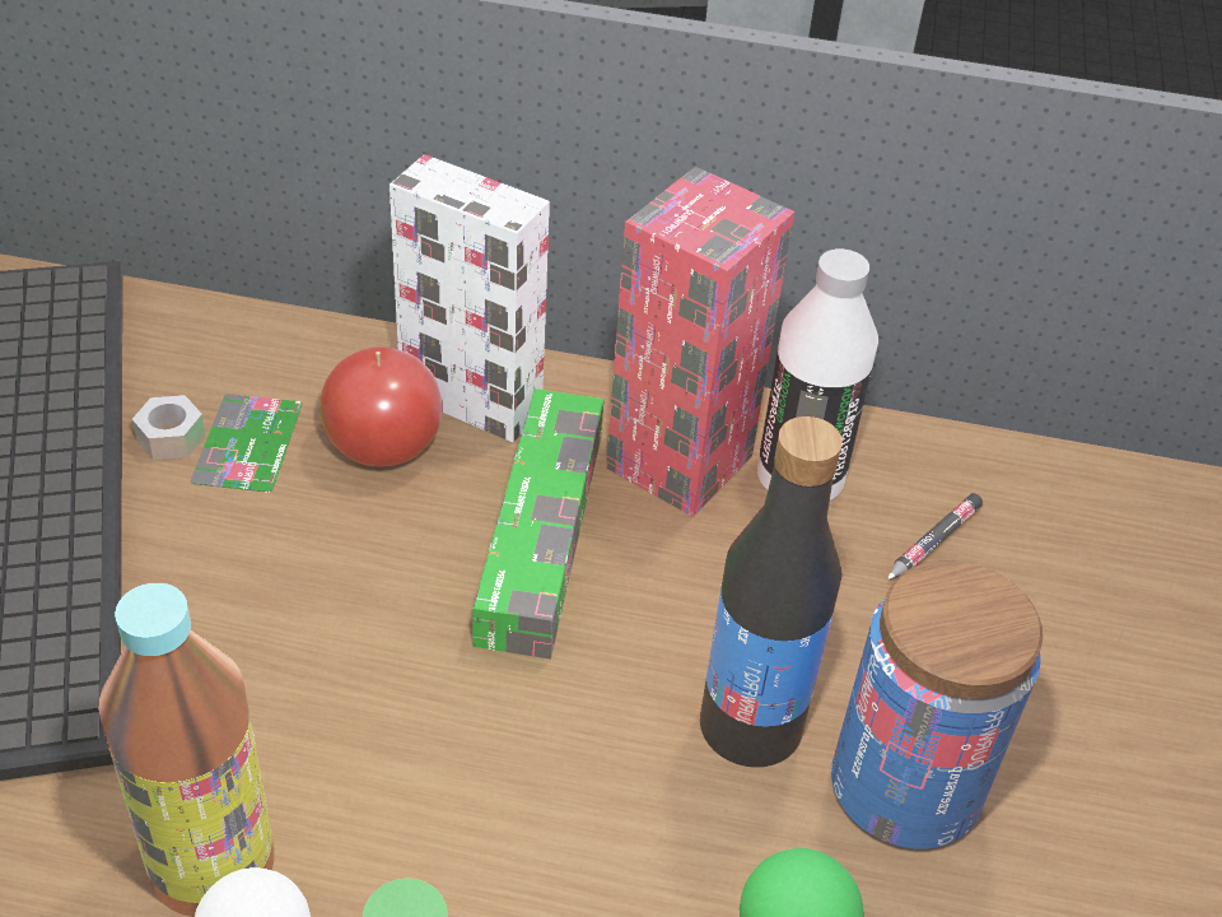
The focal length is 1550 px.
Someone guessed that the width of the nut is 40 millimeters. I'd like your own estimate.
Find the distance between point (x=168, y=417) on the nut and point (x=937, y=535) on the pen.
511 millimeters.

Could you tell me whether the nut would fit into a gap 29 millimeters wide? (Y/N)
N.

